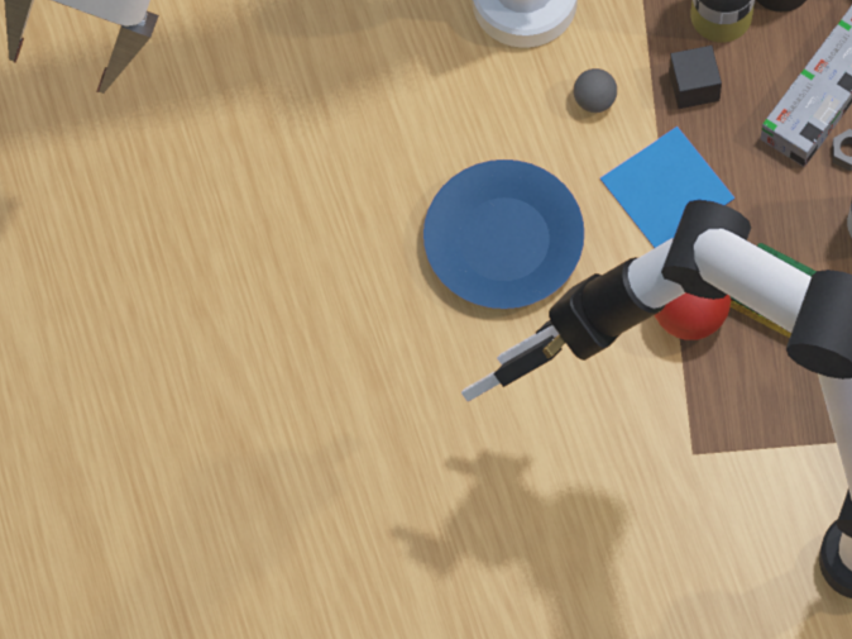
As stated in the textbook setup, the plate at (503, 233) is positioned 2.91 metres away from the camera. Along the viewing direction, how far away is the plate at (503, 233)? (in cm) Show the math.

Depth ≈ 291.0 cm, as given
No estimate is needed, so the answer is 291.0 cm.
